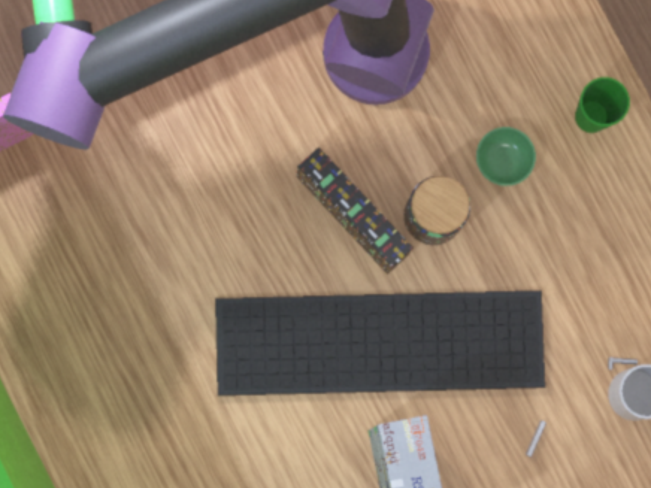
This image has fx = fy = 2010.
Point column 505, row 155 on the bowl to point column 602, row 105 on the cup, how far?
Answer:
15 centimeters
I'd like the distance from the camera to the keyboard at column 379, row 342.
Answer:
267 centimeters
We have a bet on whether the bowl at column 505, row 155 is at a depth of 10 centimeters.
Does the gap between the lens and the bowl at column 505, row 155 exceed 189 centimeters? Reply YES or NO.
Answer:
YES
